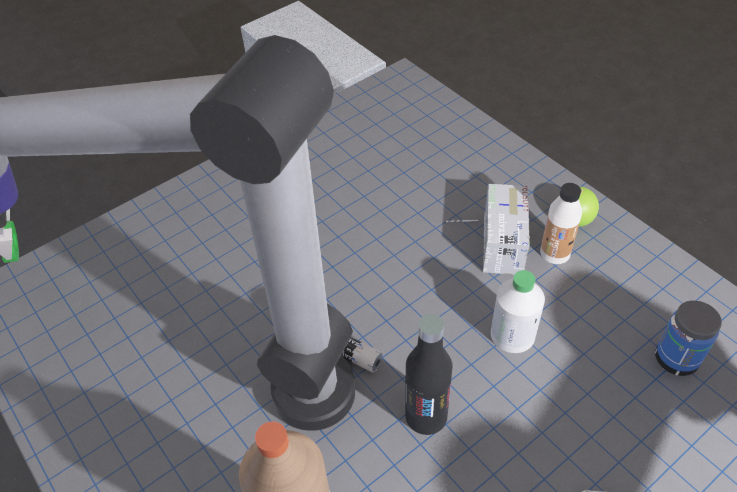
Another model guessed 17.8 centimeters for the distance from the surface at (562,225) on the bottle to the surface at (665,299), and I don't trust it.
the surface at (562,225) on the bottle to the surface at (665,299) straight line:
20.6 centimeters.
